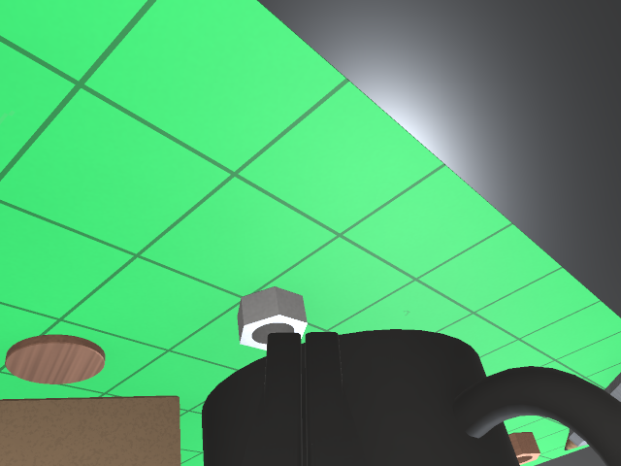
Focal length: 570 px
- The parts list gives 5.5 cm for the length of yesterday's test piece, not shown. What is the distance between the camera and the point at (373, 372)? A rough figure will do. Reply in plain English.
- The camera is separated from the point at (373, 372) by 13 cm.
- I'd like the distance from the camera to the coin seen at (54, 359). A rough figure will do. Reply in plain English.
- The z-distance from the camera to the coin seen at (54, 359) is 12 cm.
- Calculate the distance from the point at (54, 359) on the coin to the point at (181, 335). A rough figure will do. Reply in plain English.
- Measured in 3D, the distance from the point at (54, 359) on the coin to the point at (181, 335) is 3 cm.
